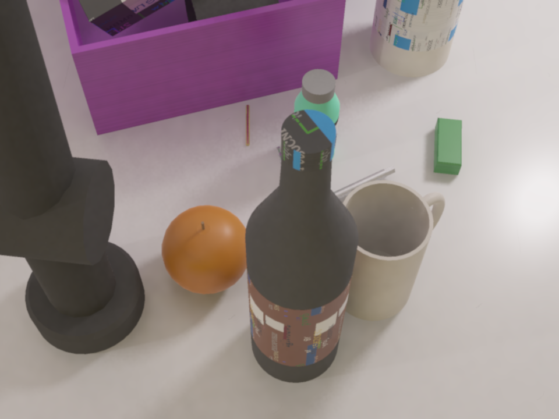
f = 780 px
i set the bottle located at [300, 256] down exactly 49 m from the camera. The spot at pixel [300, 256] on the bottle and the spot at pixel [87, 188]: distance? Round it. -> Just about 15 cm.
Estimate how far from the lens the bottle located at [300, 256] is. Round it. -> That 49 m doesn't fit this picture. I'd estimate 49 cm.
